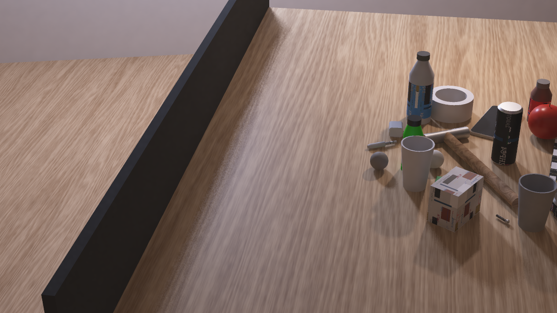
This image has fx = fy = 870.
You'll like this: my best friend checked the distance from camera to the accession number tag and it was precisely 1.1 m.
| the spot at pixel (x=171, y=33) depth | 4.7 m. |
